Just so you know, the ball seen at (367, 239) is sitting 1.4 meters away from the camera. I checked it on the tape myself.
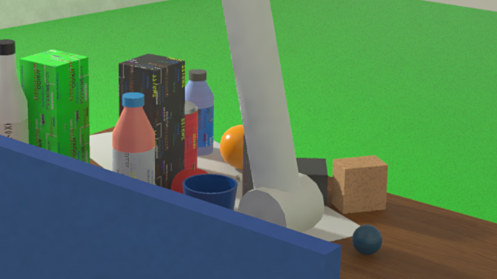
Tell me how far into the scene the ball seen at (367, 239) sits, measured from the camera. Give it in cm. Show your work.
Depth ≈ 140.0 cm (given)
Answer: 140.0 cm
